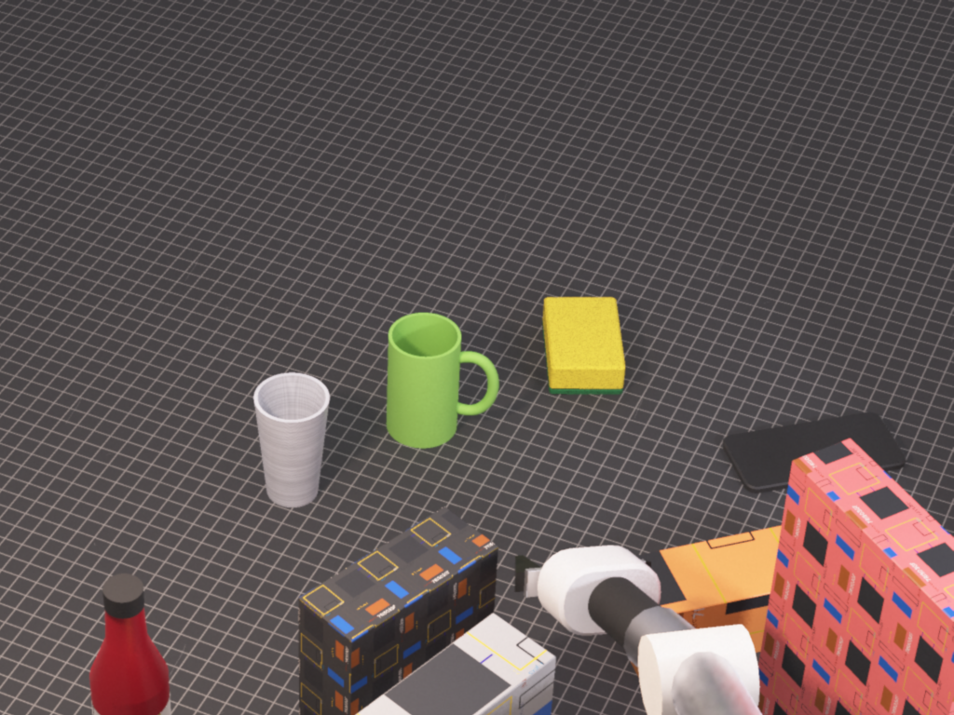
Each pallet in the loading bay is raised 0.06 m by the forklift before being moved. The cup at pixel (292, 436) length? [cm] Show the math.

Distance from the camera ≈ 222.1 cm
Edges: (292, 373), (292, 506)
Size in the image = 506 - 373 = 133 px
Focal length ≈ 2500 px
Actual size = distance from the camera * size in the image / focal length = 222.1 * 133 / 2500 = 11.8 cm
